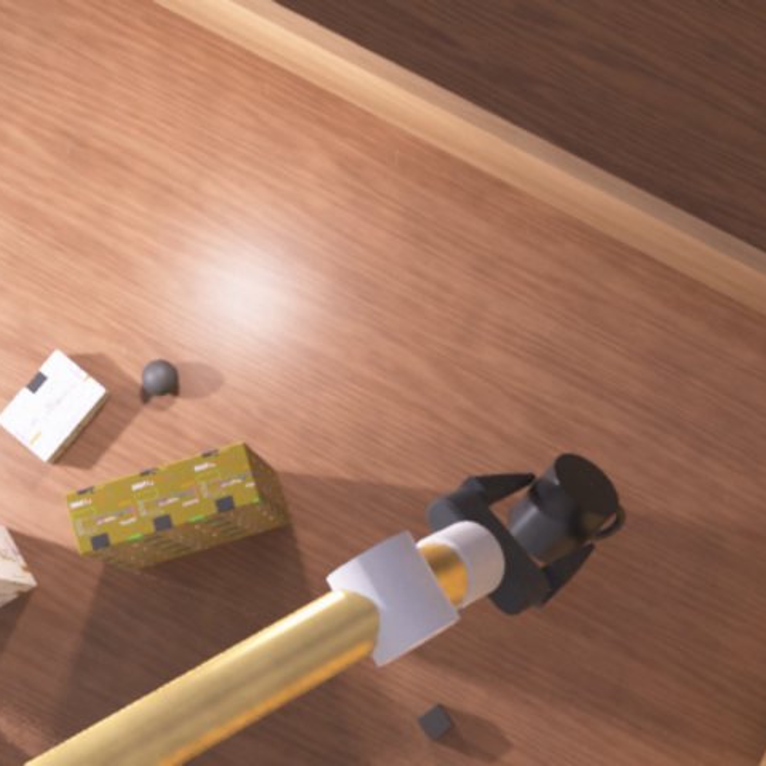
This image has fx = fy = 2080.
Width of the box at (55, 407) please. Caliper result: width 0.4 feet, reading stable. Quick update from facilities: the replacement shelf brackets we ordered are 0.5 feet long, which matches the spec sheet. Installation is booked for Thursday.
0.4 feet
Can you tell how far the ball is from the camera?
9 feet
